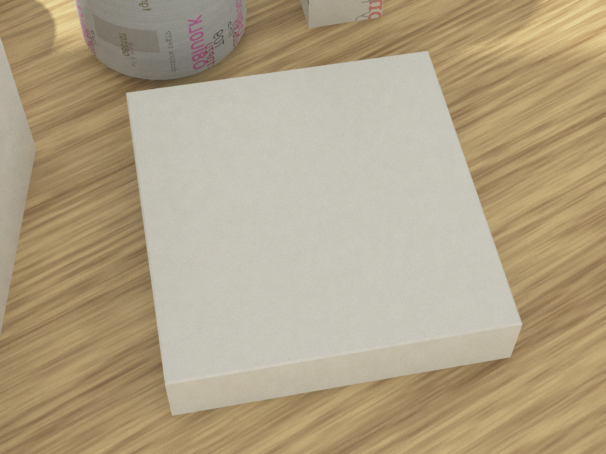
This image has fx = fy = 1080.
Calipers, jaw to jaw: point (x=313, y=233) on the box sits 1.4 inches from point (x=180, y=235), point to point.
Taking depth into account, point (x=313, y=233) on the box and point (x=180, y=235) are 1.4 inches apart.
